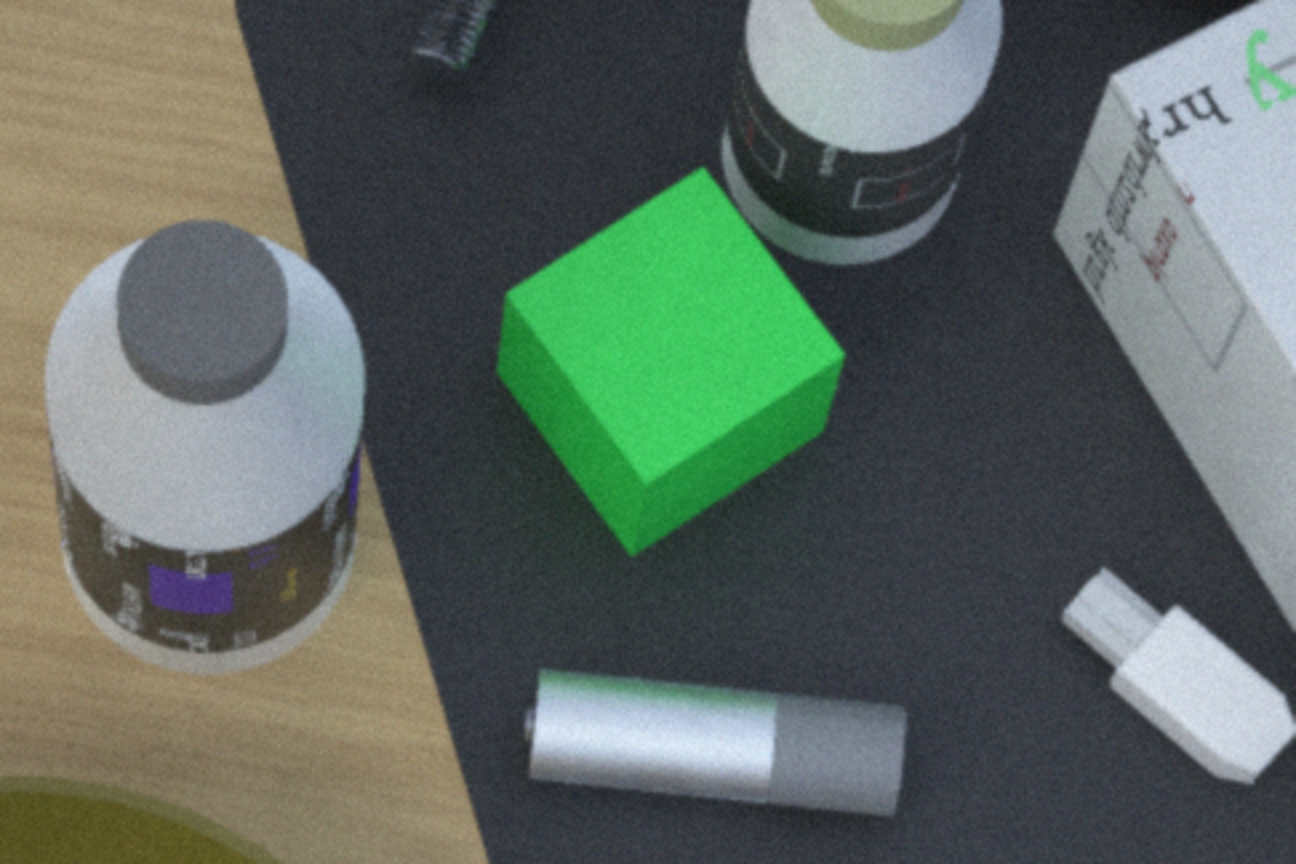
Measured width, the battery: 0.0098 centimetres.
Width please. Roughly 2.1 centimetres. The 0.0098 centimetres figure must have the wrong number or unit.
